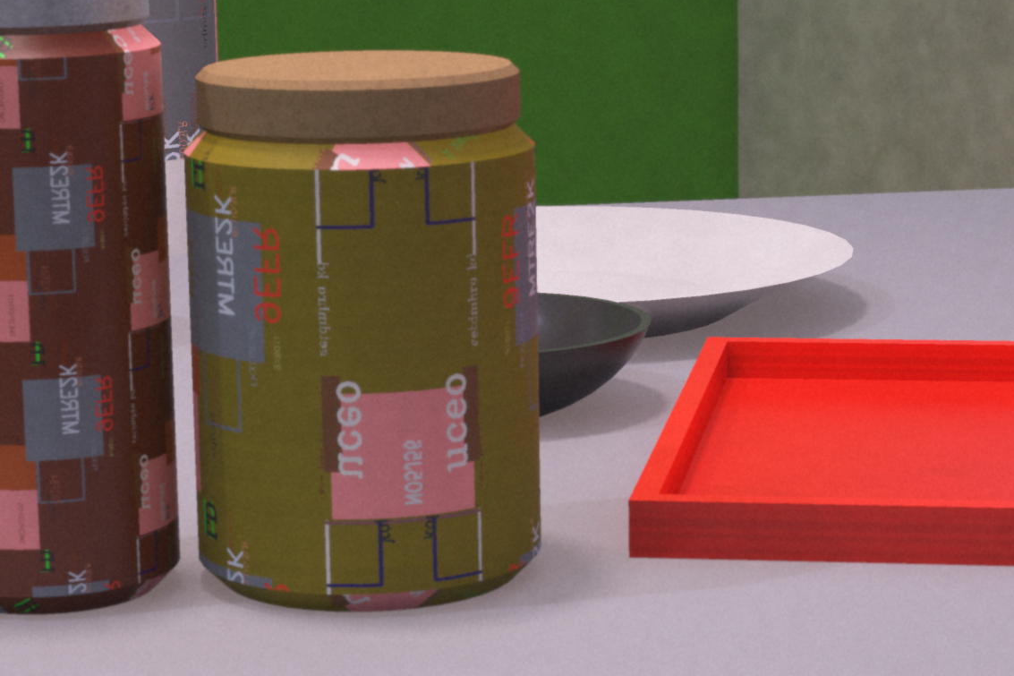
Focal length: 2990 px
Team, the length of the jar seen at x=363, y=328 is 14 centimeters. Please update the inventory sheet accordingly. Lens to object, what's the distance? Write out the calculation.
Actual span = 14.0 cm (given)
Edge pixels: (357, 51), (369, 611)
Span in the image = √((369 − 357)² + (611 − 51)²) = 560 px
Depth = focal length × actual span / span in the image = 2990 × 14.0 / 560 = 74.8 cm
